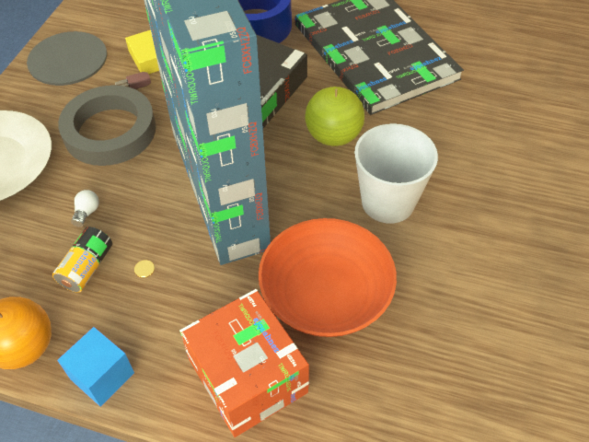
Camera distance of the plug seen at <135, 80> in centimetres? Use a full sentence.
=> The distance between the lens and the plug seen at <135, 80> is 86.2 centimeters.
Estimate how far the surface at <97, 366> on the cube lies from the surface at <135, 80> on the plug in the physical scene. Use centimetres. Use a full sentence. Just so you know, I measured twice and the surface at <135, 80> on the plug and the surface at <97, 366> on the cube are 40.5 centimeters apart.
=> Between the surface at <135, 80> on the plug and the surface at <97, 366> on the cube, the distance is 40.5 centimeters.
